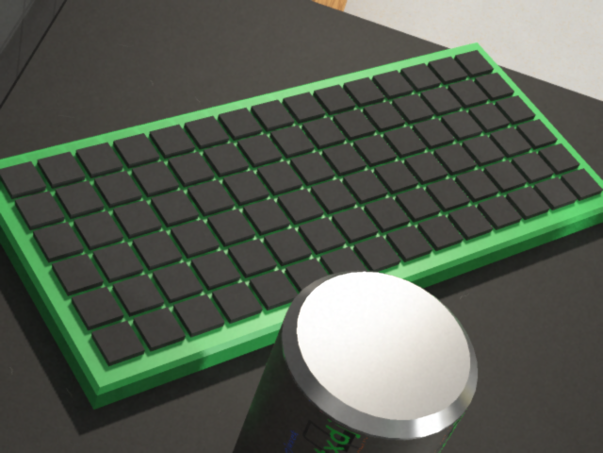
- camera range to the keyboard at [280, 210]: 22.7 inches.
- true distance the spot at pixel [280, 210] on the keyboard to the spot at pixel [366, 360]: 7.5 inches.
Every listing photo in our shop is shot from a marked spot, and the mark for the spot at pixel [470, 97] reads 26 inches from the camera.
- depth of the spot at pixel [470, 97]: 26 inches.
